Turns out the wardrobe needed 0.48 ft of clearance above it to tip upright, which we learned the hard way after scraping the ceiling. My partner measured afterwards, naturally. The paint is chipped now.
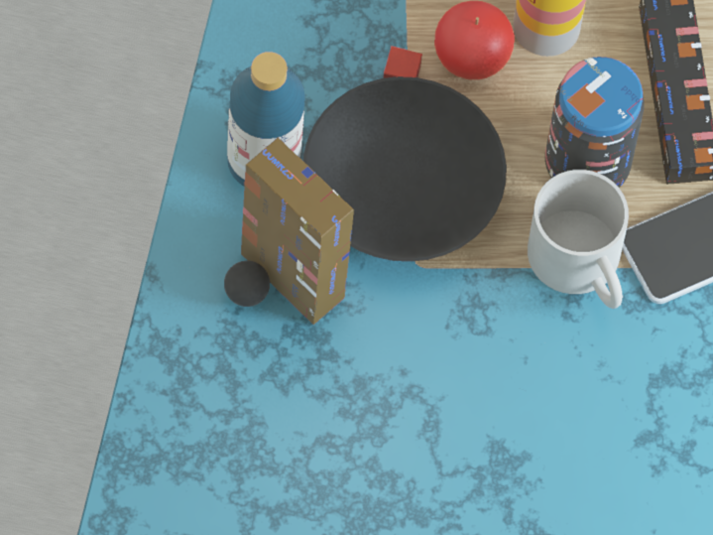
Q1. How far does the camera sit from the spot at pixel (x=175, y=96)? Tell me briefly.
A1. Maybe 17 ft.

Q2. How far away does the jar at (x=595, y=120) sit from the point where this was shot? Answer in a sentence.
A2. I'd estimate 14 ft.

